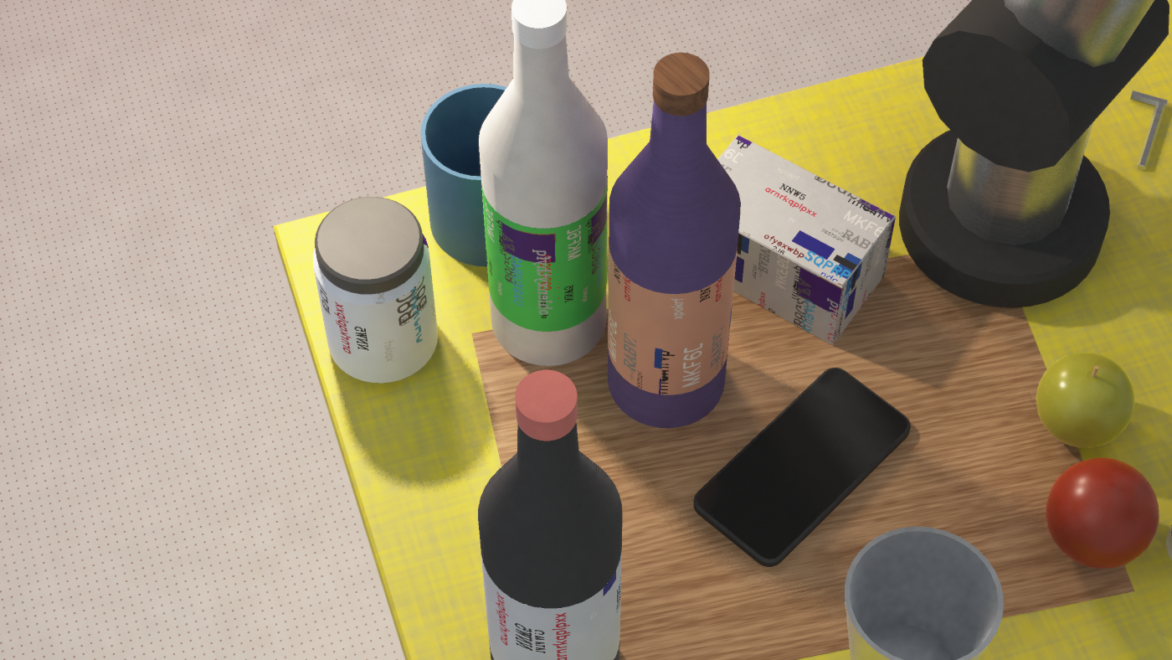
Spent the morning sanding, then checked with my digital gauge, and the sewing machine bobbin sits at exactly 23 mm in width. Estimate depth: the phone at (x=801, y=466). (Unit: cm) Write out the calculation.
True size ≈ 6.9 cm
Opposite edges: (764, 428), (839, 503)
Apparent size = √((839 - 764)² + (503 - 428)²) = 106 px
Focal length ≈ 2190 px
Distance = focal length × true size / apparent size = 2190 × 6.9 / 106 = 142.6 cm
